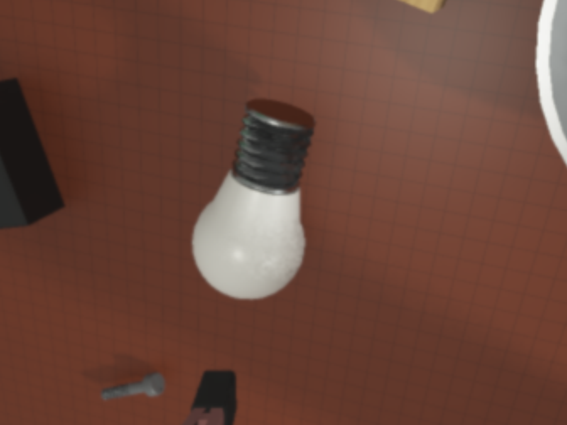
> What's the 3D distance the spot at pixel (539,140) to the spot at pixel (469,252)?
1.9 in
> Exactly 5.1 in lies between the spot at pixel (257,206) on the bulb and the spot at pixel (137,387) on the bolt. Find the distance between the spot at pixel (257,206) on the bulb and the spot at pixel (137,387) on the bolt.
5.1 in
